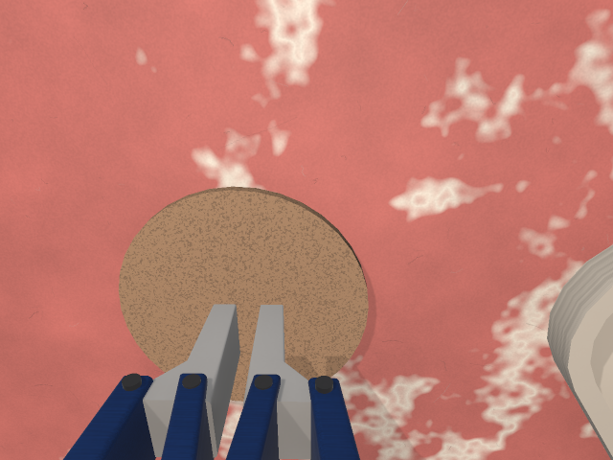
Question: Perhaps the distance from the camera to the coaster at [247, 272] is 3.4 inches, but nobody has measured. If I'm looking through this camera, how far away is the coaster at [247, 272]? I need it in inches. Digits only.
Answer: 6.6

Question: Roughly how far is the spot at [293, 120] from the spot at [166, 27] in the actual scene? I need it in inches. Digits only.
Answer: 1.9

